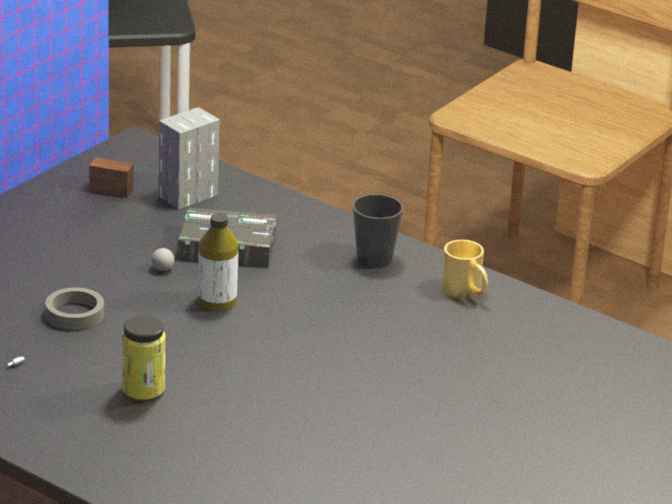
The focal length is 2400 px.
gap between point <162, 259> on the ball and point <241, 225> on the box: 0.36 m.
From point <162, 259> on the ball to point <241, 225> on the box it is 0.36 m.
